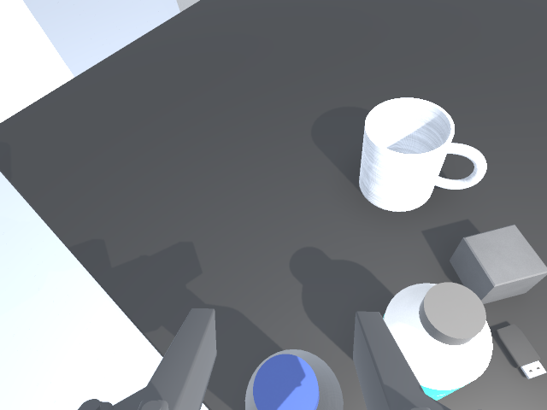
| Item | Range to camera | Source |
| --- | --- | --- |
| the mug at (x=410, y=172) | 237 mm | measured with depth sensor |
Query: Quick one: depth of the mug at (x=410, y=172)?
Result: 237 mm
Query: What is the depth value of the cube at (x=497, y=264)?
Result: 207 mm
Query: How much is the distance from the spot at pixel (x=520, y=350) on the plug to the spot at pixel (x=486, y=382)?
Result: 27 mm
